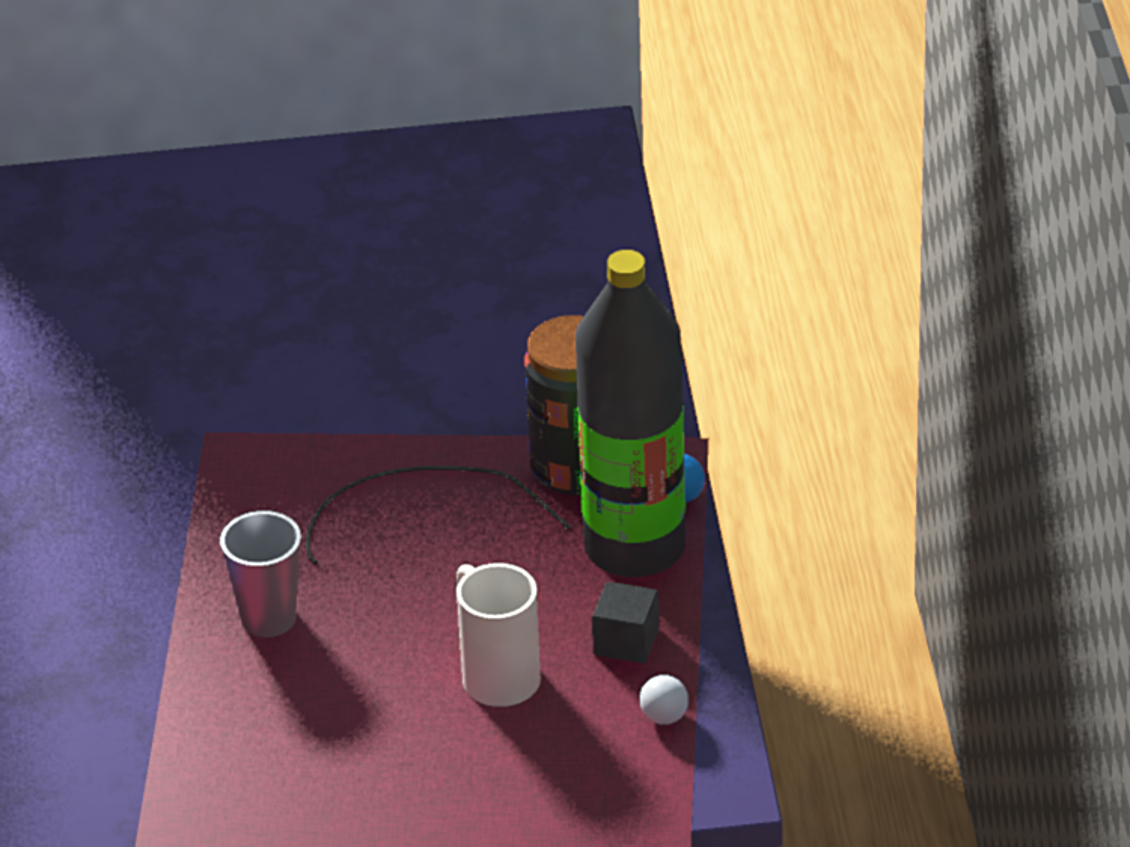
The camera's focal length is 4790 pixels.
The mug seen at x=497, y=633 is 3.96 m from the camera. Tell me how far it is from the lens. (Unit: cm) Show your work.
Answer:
Distance ≈ 396.0 cm, as given
There's nothing to calculate: the depth is 396.0 cm.
